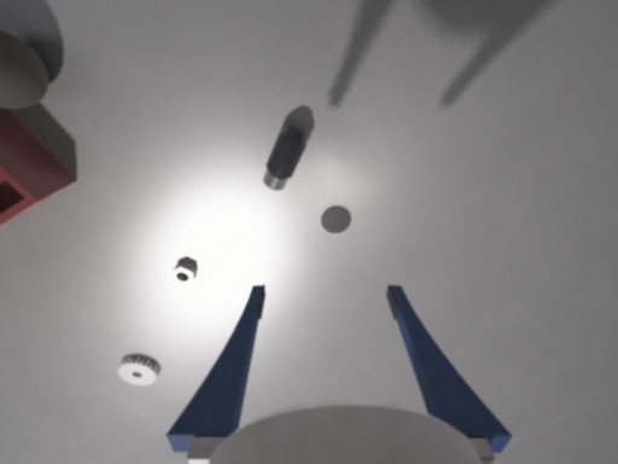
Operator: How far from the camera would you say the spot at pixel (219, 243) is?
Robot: Seen from the camera, the spot at pixel (219, 243) lies at a depth of 10.2 inches.
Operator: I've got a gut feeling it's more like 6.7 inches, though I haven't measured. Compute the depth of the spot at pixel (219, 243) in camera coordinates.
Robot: Measured from the camera, the spot at pixel (219, 243) is 10.2 inches away.
